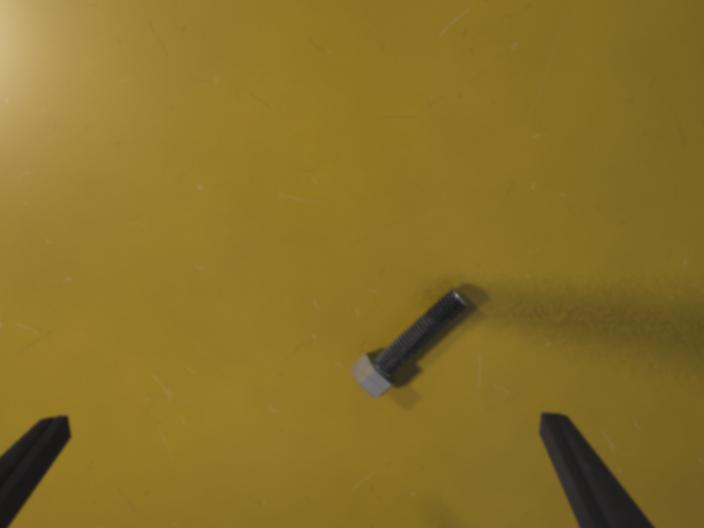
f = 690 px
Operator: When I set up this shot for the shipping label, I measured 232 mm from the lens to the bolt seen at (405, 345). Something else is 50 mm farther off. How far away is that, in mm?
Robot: That comes to 282 mm.
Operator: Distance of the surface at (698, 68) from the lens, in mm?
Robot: 214 mm.
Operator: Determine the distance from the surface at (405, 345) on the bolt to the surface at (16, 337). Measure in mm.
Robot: Straight line: 132 mm.
